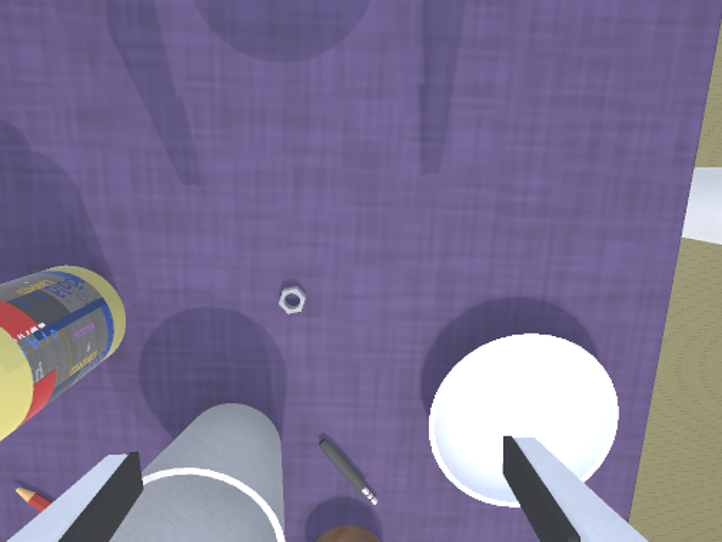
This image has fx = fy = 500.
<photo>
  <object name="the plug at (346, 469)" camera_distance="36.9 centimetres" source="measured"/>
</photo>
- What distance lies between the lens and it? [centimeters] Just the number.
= 36.9
